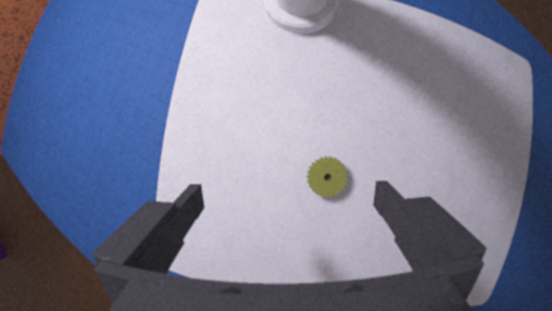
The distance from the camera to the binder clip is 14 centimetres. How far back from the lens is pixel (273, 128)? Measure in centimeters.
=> 28
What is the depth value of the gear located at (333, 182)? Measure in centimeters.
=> 26
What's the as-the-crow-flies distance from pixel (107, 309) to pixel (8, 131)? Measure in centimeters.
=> 136
